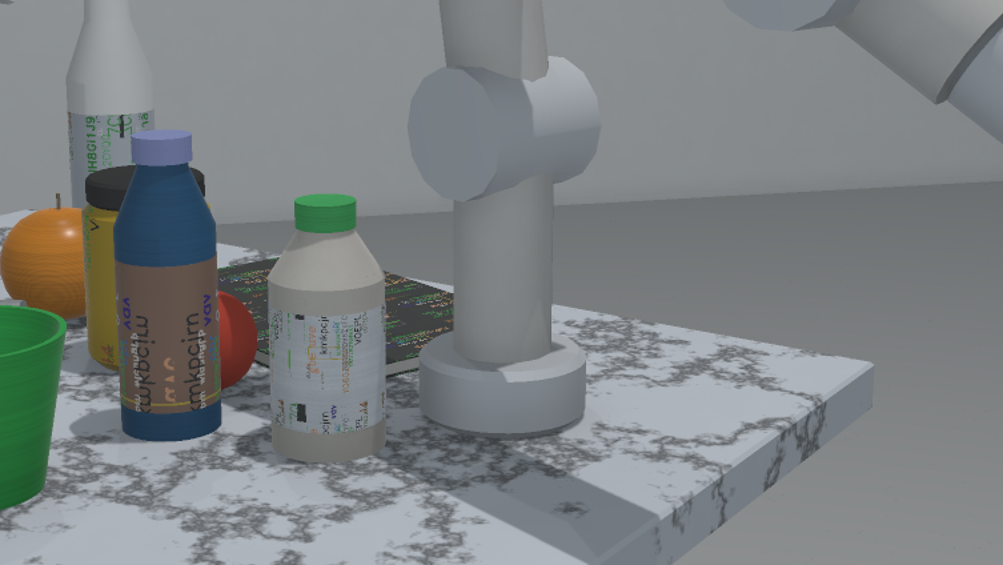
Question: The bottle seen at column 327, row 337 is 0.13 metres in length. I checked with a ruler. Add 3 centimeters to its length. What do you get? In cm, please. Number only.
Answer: 16

